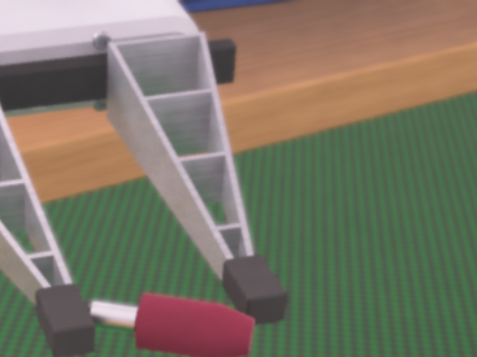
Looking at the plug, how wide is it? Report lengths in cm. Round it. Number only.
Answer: 1
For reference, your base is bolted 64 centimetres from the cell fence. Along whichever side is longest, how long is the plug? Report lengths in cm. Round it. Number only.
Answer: 3
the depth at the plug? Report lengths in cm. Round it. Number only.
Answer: 28
